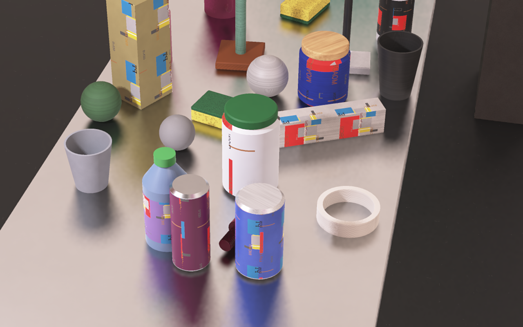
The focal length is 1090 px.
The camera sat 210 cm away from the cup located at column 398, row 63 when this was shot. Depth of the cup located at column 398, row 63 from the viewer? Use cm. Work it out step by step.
Depth = 210.0 cm (your figure)
Answer: 210.0 cm
